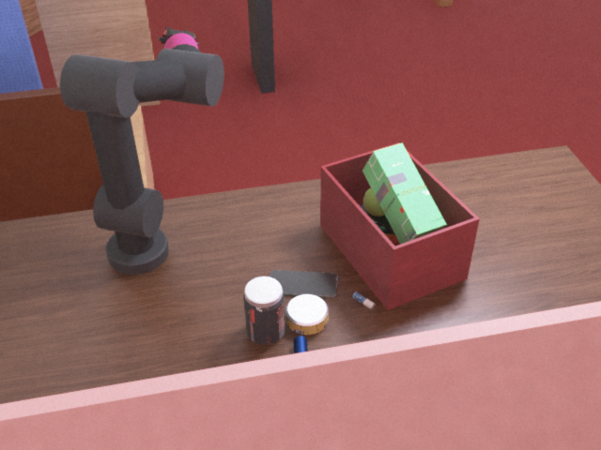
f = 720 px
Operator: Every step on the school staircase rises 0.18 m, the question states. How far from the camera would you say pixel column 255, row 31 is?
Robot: 3.46 m
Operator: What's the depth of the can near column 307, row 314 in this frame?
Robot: 1.42 m
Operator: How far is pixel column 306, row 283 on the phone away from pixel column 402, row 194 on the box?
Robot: 0.28 m
